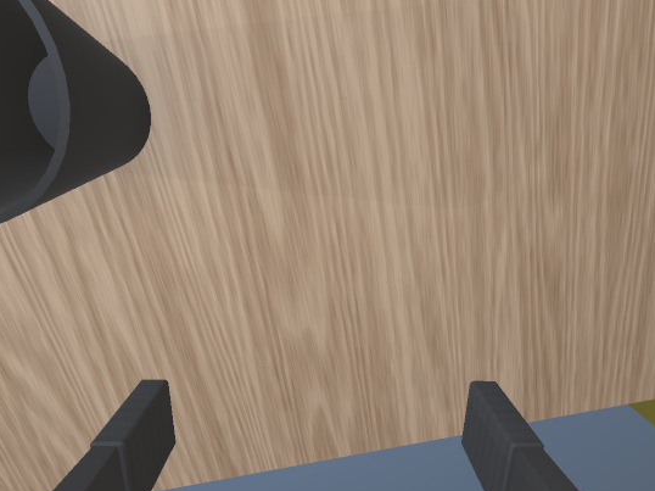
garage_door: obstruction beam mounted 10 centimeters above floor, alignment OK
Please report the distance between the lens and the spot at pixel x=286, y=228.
21.6 centimeters.
